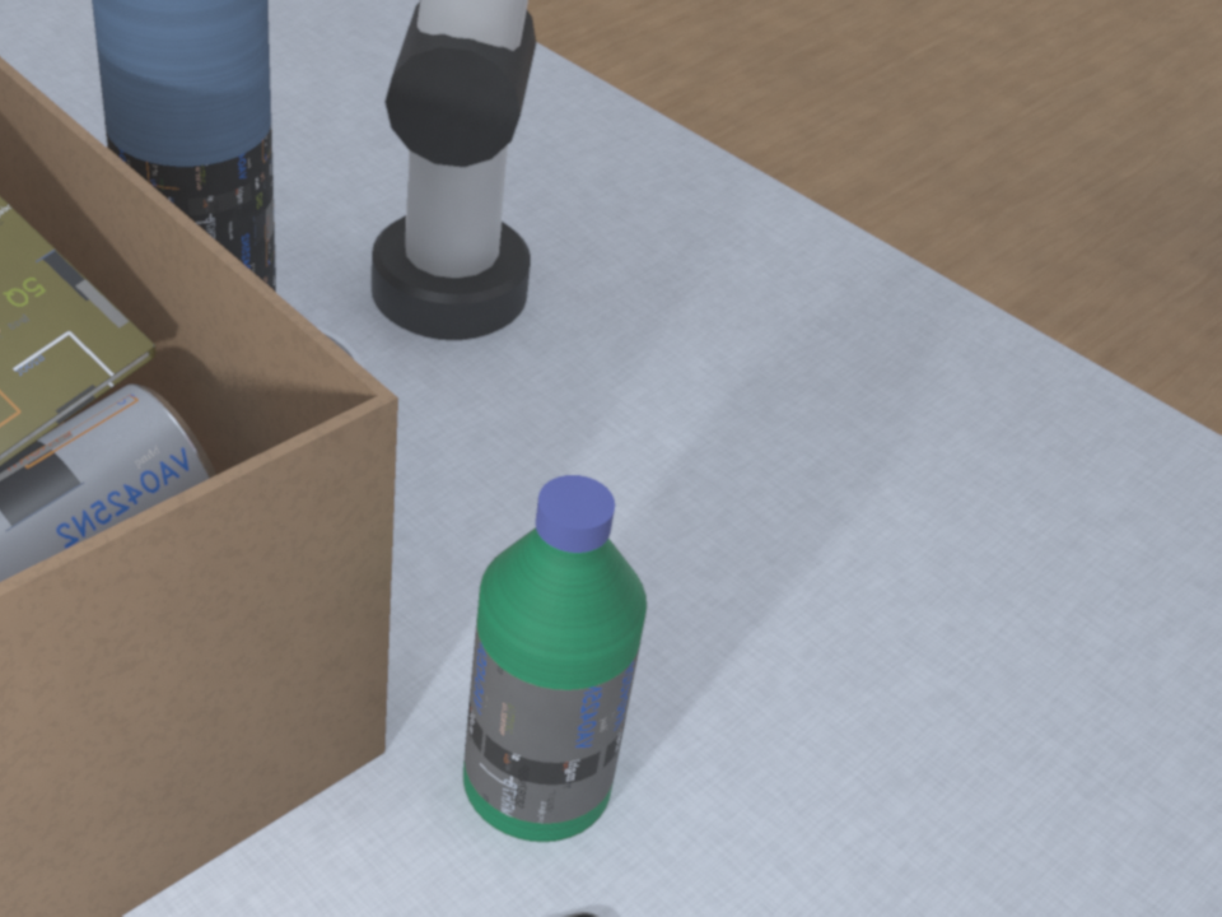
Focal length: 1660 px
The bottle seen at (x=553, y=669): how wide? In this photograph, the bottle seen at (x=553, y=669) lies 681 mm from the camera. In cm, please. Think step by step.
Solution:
Distance ≈ 68.1 cm (from the question)
Endpoints: (474, 644), (634, 671)
Size in the image = sqrt((634 - 474)^2 + (671 - 644)^2) = 162 px
Real size = distance * size in the image / focal length = 68.1 * 162 / 1660 = 6.6 cm
